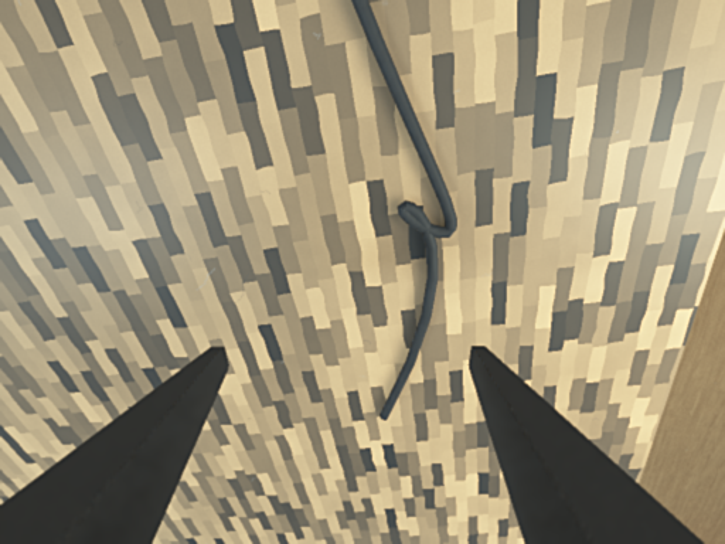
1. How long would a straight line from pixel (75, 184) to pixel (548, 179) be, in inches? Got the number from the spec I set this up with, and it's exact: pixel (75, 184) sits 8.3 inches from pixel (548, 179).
8.3 inches
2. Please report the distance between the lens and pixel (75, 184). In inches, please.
roughly 6 inches
